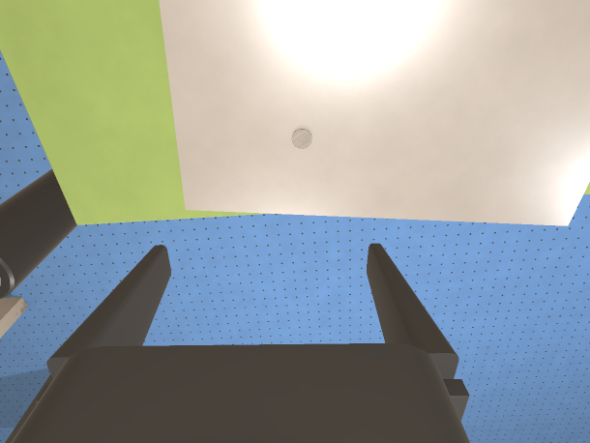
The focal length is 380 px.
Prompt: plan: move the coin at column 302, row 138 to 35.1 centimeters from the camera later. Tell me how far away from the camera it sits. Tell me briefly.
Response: The depth is 37.7 centimeters.

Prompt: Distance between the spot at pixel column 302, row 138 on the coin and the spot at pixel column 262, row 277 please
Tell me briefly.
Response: Estimated: 92.2 centimeters.

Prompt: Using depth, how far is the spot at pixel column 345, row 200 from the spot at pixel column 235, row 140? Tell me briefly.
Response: Estimated: 13.4 centimeters.

